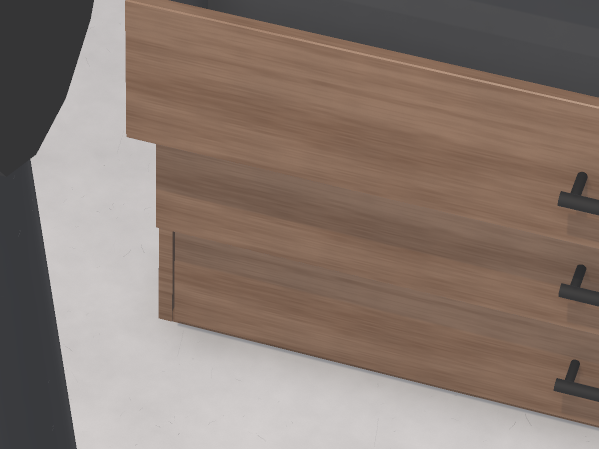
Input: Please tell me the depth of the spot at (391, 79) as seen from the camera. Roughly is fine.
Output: 189cm
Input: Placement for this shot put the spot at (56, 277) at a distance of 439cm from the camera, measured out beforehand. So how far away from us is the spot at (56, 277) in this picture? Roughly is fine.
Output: 439cm
